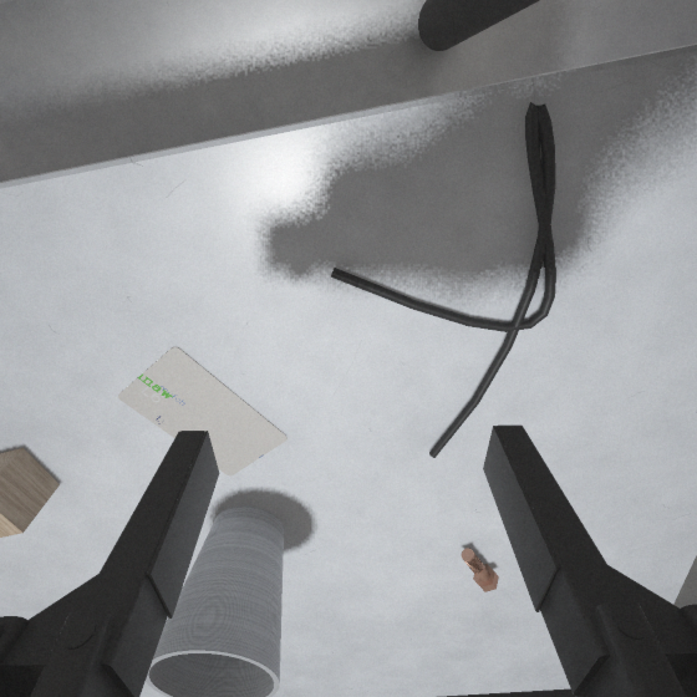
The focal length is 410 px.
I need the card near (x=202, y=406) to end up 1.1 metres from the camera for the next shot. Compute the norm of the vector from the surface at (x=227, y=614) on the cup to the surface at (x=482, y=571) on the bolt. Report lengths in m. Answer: ~0.186 metres
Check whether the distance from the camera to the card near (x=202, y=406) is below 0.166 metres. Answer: nope
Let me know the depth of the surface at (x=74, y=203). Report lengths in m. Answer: ~0.176 metres
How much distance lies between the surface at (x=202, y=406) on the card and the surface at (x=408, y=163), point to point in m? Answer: ~0.168 metres
